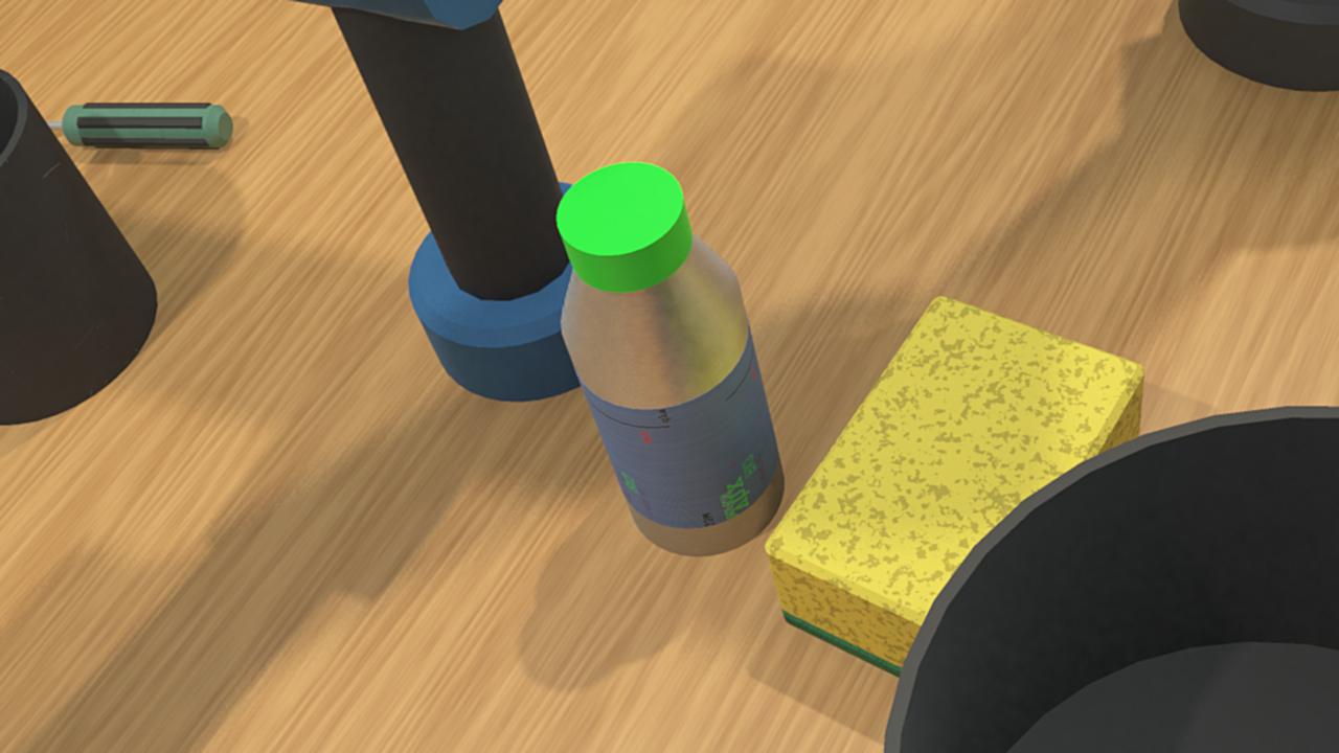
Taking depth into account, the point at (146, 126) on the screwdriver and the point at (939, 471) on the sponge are 13.8 inches apart.
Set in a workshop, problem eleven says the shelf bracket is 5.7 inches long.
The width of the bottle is 1.7 inches.
